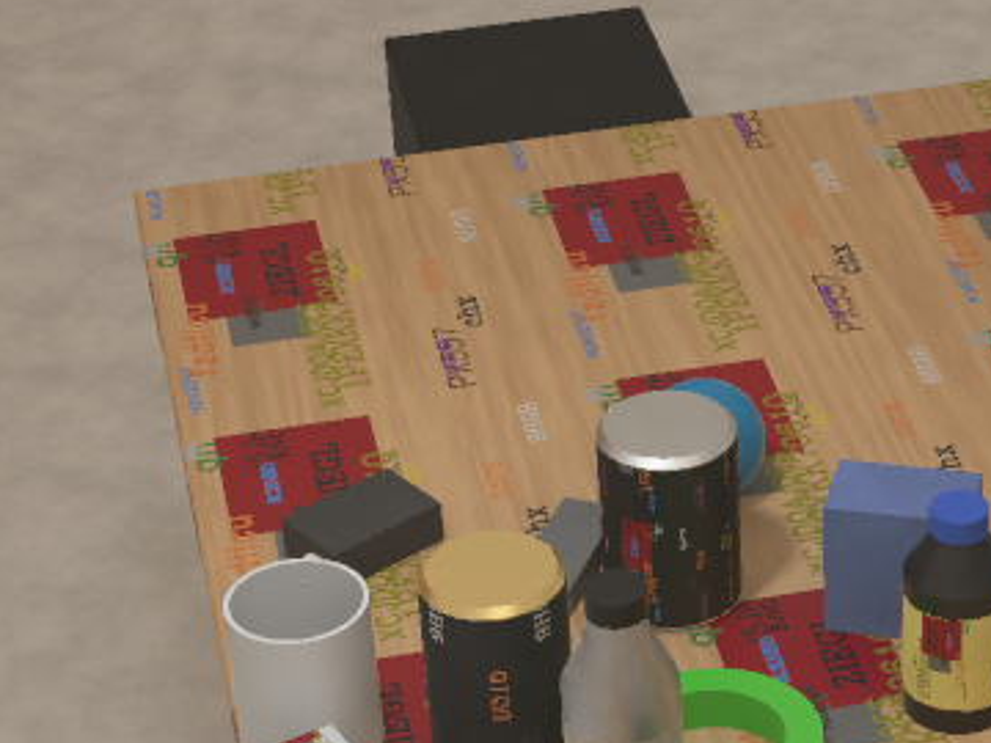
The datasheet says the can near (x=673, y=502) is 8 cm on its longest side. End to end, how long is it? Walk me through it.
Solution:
Actual size ≈ 8.0 cm (from the question)
No estimate is needed, so the answer is 8.0 cm.
